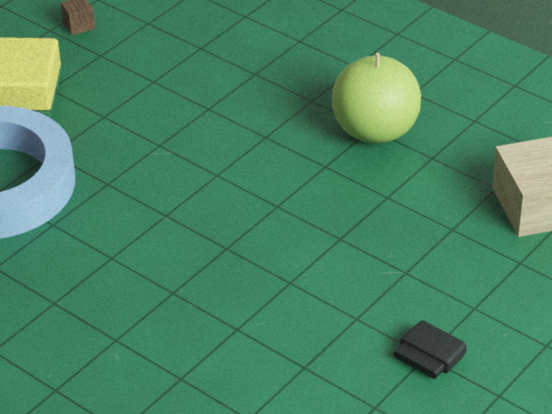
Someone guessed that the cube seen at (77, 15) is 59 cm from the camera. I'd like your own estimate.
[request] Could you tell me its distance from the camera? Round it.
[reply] 127 cm
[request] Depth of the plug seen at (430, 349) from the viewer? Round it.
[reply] 101 cm
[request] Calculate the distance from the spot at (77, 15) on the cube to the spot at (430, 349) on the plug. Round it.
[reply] 42 cm
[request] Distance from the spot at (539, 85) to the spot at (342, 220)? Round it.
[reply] 21 cm
